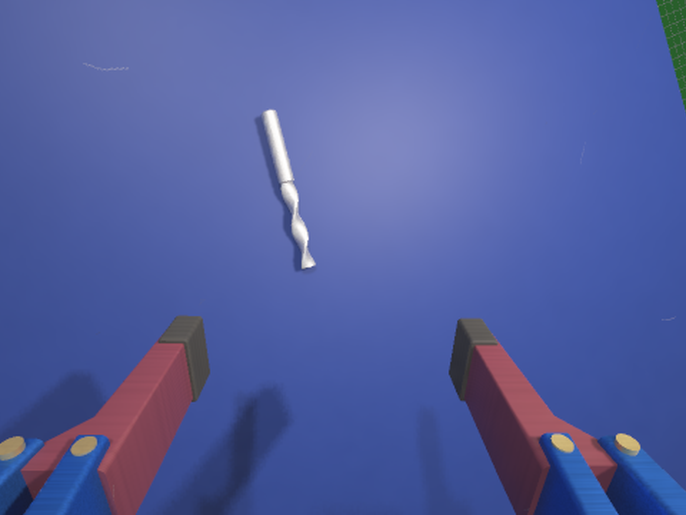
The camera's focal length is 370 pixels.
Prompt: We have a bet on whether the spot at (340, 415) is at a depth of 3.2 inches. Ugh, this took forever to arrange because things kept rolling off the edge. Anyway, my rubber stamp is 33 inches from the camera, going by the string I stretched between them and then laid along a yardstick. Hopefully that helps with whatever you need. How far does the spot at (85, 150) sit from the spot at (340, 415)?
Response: 8.1 inches

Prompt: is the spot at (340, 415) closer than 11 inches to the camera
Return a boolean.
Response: True

